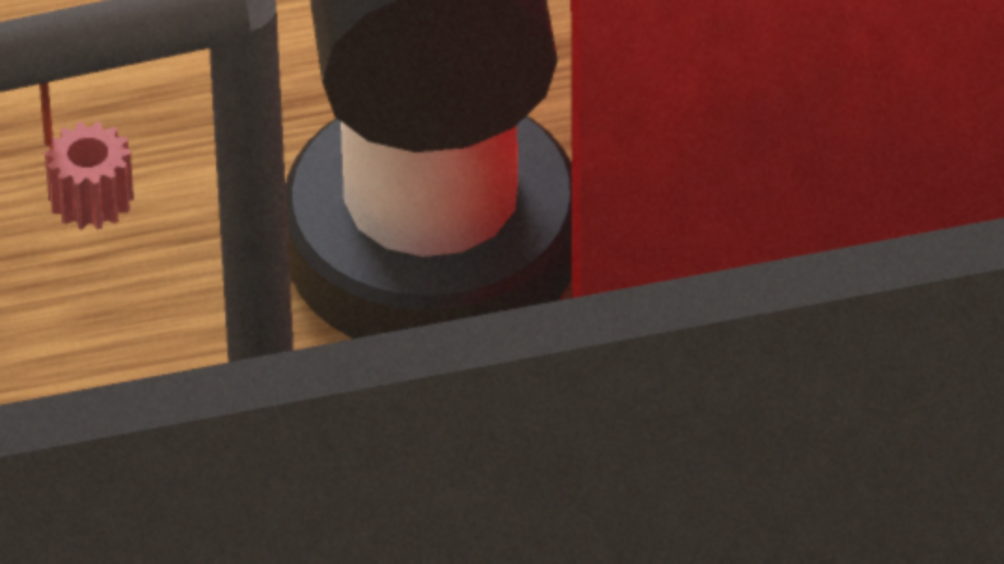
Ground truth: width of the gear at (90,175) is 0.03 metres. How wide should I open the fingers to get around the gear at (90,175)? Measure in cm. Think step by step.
Physical size = 3.0 cm, as given
There's nothing to calculate: the width is 3.0 cm.
